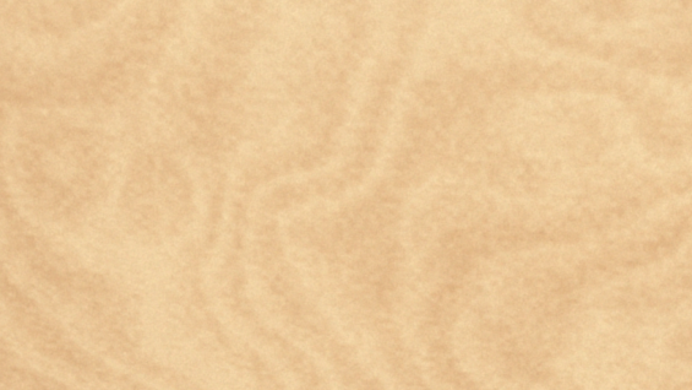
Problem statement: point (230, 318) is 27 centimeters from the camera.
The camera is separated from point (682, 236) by 23.5 centimeters.
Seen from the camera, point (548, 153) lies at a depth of 22.8 centimeters.
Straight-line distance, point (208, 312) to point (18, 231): 4 centimeters.
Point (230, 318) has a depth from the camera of 27 centimeters.
